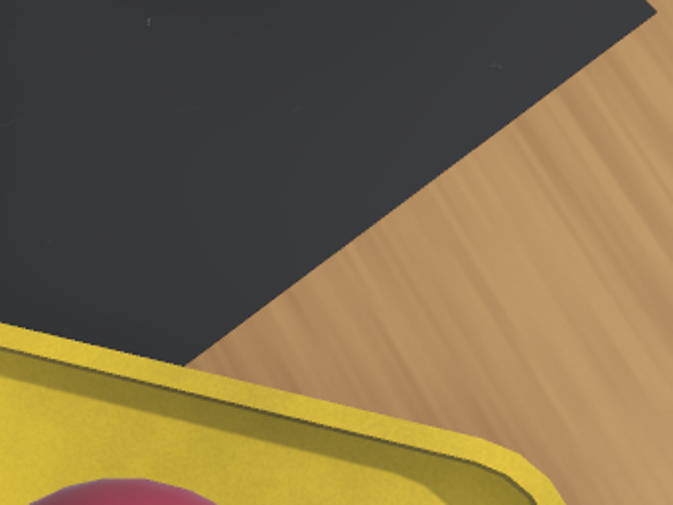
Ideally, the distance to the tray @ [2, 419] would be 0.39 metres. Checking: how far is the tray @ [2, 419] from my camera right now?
0.216 metres
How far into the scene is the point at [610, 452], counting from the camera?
0.21 metres
